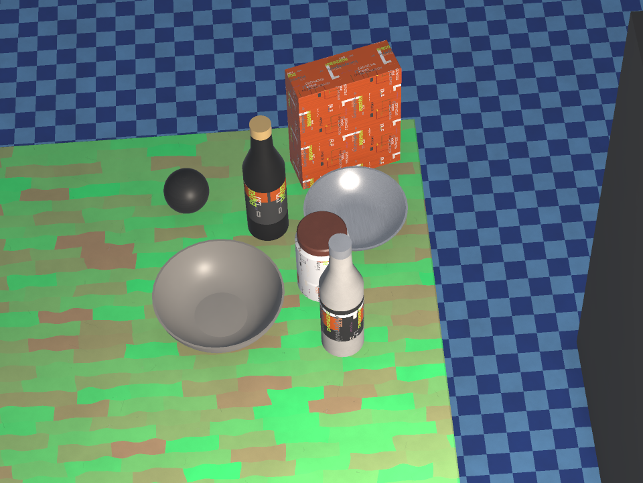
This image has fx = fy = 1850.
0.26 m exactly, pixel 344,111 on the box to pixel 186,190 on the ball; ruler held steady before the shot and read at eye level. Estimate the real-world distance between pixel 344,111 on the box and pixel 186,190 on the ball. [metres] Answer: You said it's 0.26 m.
